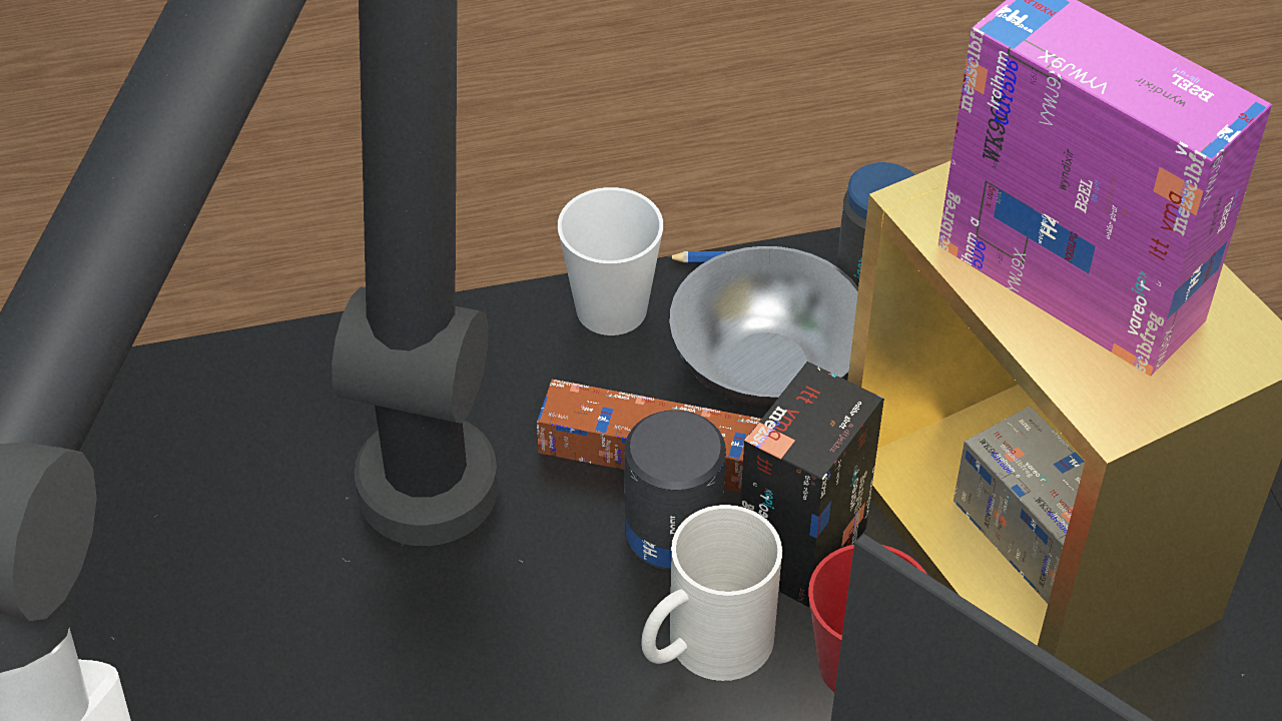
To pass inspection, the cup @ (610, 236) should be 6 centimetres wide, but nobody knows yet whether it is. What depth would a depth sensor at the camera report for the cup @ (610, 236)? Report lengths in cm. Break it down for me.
Physical span ≈ 7.4 cm
Edge pixels: (563, 252), (654, 269)
Apparent span = √((654 − 563)² + (269 − 252)²) = 93 px
Focal length ≈ 2130 px
Depth = focal length × physical span ÷ apparent span = 2130 × 7.4 ÷ 93 = 169.5 cm
